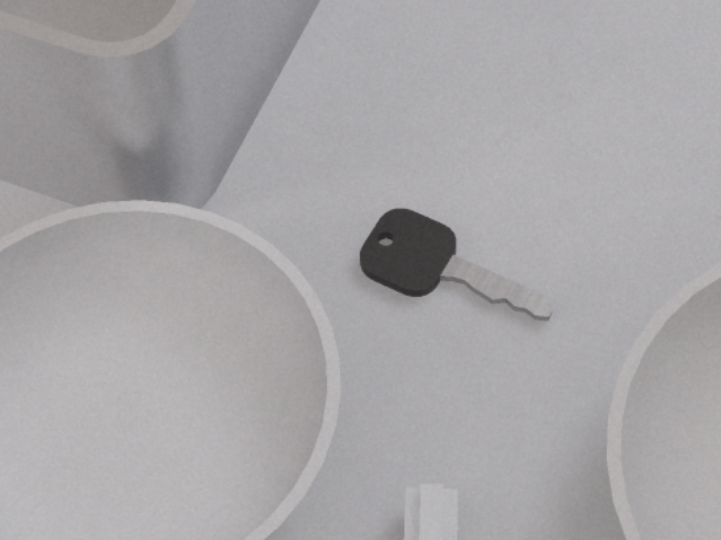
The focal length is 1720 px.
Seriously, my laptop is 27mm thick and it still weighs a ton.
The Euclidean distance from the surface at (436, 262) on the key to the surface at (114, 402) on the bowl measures 85mm.
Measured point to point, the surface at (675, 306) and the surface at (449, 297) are 59mm apart.
